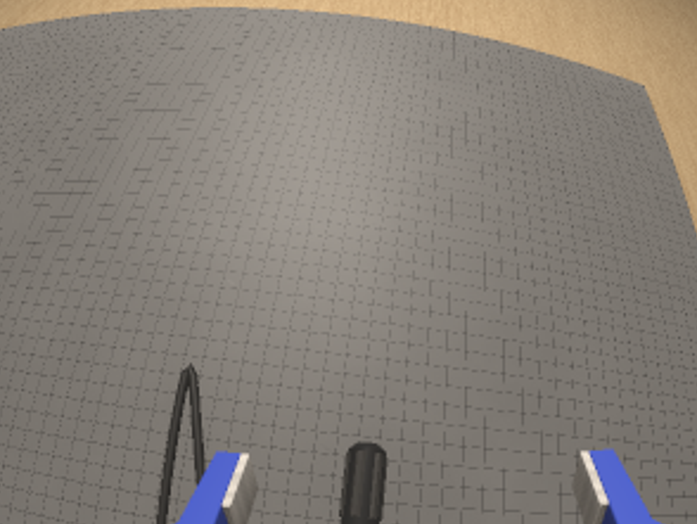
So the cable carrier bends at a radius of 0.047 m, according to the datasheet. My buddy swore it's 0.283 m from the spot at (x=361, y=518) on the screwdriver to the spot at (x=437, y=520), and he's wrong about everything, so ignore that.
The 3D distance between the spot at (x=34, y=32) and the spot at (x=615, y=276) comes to 0.591 m.
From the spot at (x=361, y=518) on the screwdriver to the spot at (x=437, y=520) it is 0.042 m.
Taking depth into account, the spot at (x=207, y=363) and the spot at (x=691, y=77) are 2.477 m apart.
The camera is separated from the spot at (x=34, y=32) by 0.448 m.
